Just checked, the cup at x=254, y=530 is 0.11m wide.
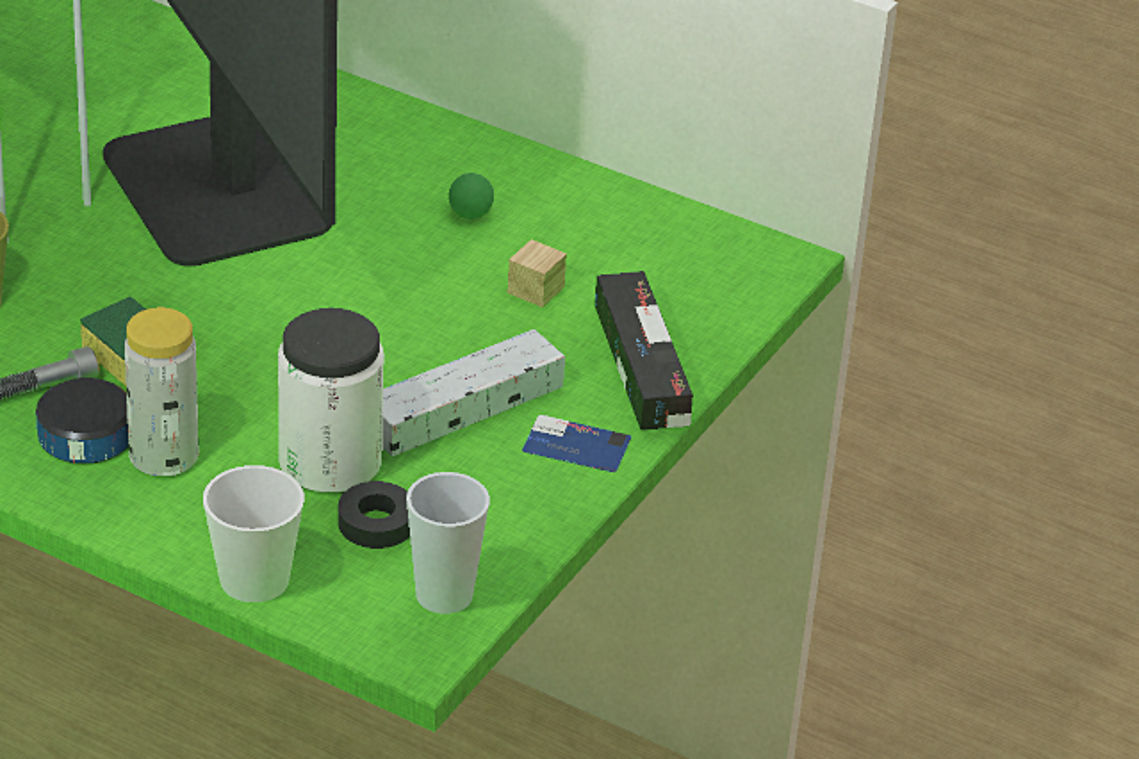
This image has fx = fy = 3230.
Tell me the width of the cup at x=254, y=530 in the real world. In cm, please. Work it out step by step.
Actual size: about 11.0 cm (your figure)
No estimate is needed, so the answer is 11.0 cm.
